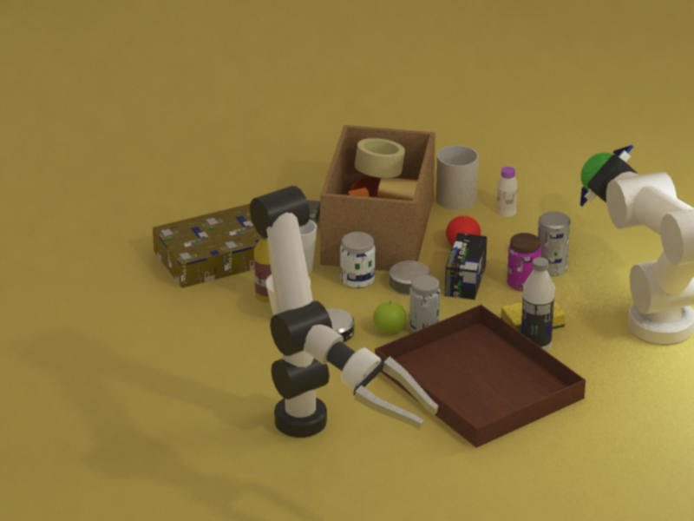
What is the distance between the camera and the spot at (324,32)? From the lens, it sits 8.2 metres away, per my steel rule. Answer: 8.2 metres
